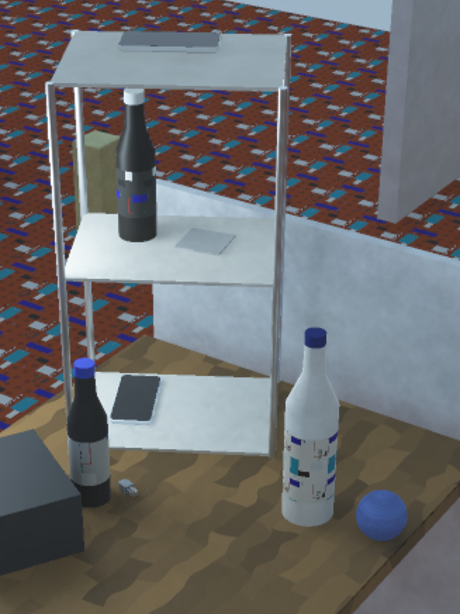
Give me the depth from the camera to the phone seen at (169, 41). 212 centimeters
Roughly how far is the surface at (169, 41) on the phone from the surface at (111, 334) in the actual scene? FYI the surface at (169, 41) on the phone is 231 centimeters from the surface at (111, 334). 231 centimeters
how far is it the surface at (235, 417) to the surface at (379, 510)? 42 centimeters
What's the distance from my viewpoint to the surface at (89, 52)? 227 centimeters
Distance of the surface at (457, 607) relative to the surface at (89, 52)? 123 centimeters
